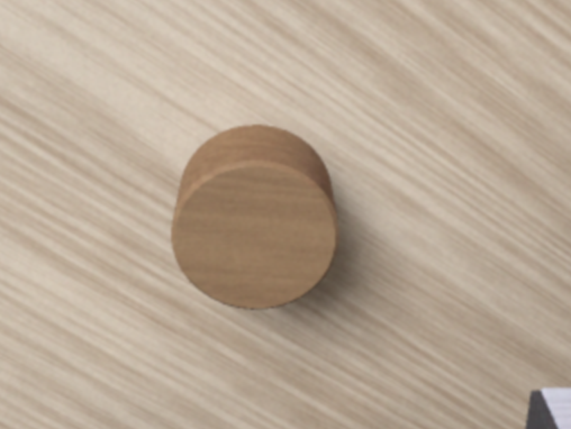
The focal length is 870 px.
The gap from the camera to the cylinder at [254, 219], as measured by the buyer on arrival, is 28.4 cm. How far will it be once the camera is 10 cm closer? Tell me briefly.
Going by the figure you gave, it's 18.4 cm.

